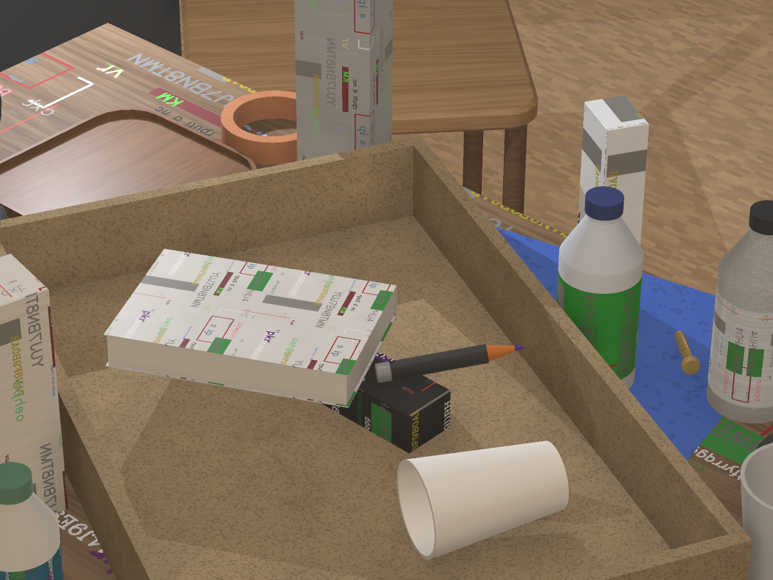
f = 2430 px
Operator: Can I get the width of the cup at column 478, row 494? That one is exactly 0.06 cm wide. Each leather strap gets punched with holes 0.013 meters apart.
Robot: That 0.06 cm doesn't fit this picture. I'd estimate 0.06 meters.
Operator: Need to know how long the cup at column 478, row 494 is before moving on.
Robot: About 0.13 meters.
